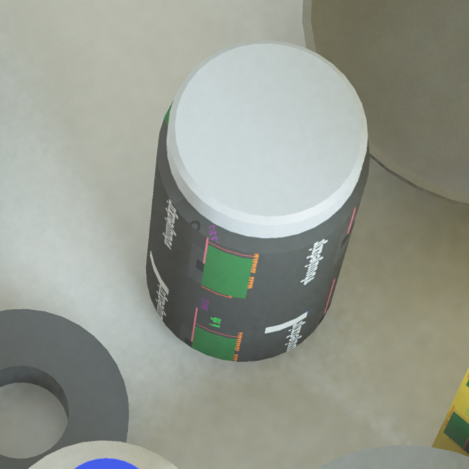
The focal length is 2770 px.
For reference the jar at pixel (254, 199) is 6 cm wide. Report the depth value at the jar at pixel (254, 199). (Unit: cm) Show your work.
Actual size ≈ 6.0 cm (your figure)
Edges: (155, 172), (352, 229)
Size in pixels = √((352 − 155)² + (229 − 172)²) = 205 px
Depth = focal length × actual size / size in pixels = 2770 × 6.0 / 205 = 81.1 cm
